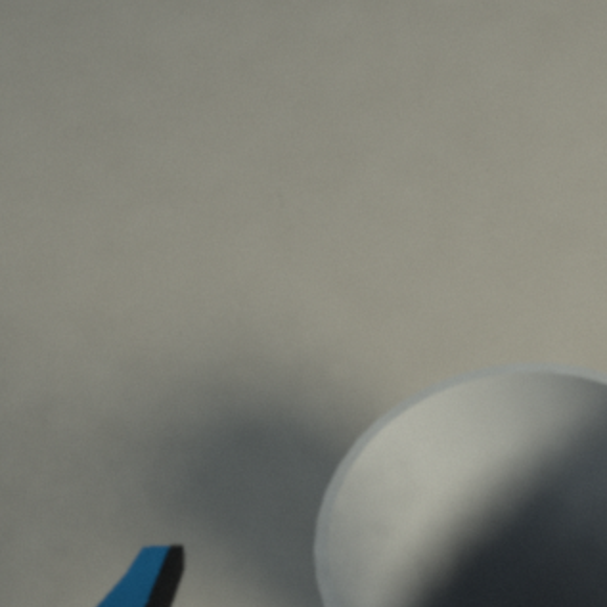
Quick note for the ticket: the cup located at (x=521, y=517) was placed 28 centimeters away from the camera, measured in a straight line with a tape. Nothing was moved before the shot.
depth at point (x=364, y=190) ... 53 centimeters
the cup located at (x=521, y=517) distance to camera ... 28 centimeters
